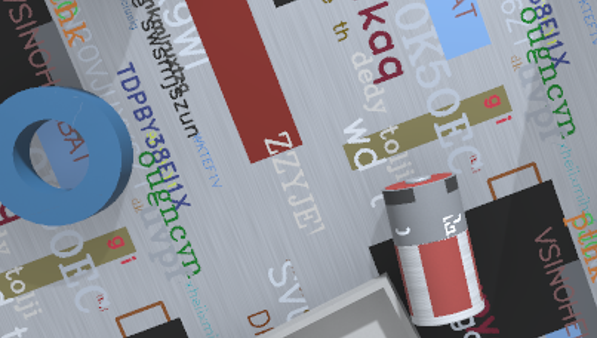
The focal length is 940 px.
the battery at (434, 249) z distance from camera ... 39.2 cm
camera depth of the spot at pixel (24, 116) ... 41.7 cm
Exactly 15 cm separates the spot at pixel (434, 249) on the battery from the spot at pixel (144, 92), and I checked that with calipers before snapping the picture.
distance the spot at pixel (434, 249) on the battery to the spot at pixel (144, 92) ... 15 cm
